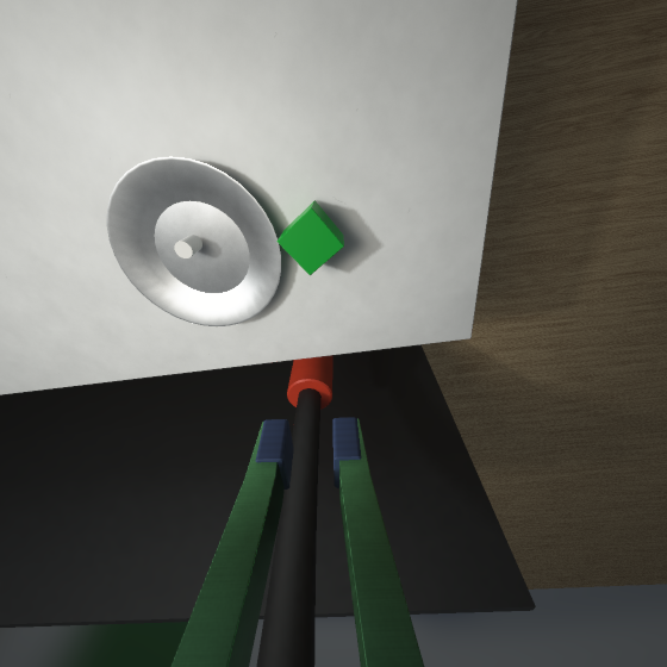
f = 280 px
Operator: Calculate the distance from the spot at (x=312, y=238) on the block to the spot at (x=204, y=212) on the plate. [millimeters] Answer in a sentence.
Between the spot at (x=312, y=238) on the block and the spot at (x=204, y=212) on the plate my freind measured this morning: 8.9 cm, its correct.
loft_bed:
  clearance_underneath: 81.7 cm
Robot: That's given as 89 mm.
